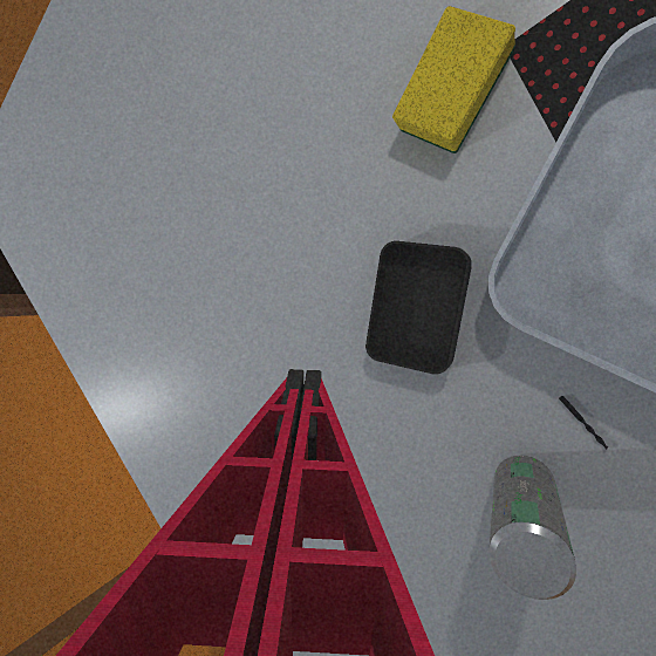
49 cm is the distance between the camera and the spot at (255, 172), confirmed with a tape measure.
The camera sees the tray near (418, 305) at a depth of 41.6 cm.
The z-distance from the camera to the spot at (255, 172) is 49 cm.
